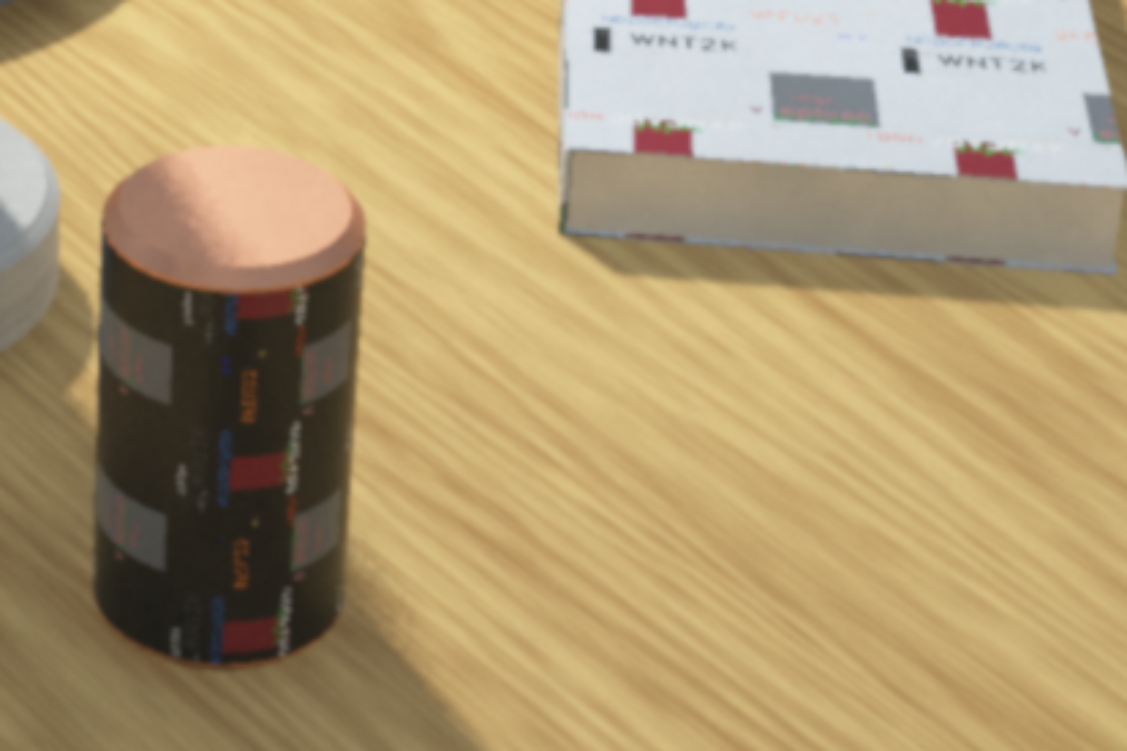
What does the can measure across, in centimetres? 6.4 cm
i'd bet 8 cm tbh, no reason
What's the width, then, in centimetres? 6.4 cm
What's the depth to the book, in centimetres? 127.7 cm
